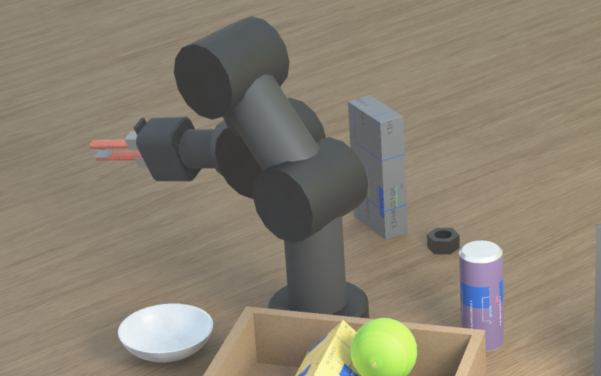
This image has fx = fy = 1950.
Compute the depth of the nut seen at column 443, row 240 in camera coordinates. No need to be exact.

9 ft

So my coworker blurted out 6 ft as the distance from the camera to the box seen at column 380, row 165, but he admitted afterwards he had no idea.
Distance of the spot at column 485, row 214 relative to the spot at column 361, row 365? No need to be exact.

2 ft

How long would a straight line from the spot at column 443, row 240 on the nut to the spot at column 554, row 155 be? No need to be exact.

1 ft

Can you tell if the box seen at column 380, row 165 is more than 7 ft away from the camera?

Yep

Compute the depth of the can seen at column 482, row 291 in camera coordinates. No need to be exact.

8 ft

